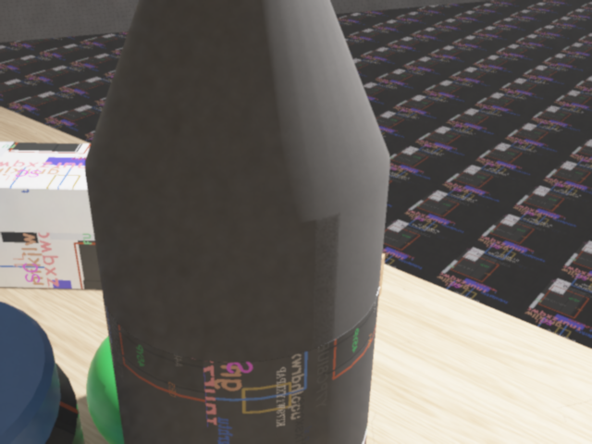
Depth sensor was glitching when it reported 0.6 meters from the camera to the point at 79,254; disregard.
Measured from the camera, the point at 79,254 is 0.436 meters away.
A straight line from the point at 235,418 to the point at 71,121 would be 2.215 meters long.
